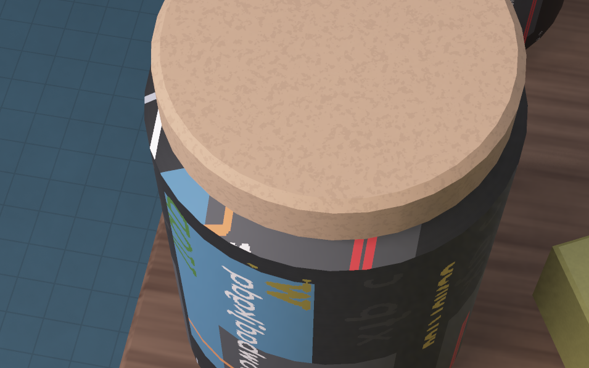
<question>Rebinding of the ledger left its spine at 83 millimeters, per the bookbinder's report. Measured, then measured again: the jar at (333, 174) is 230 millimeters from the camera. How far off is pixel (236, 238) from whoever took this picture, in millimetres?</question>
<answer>about 245 millimeters</answer>
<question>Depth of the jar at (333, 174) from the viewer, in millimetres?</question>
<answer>230 millimeters</answer>
